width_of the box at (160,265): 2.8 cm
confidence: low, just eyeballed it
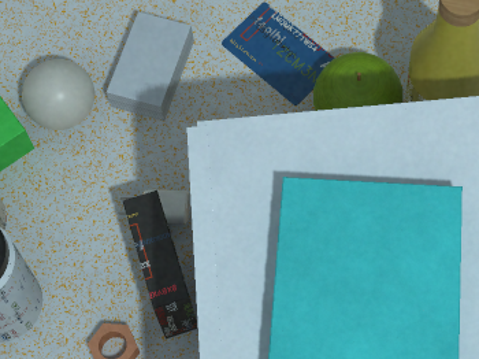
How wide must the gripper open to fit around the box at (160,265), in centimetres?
2.5 cm.

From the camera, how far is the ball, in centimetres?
108.3 cm.

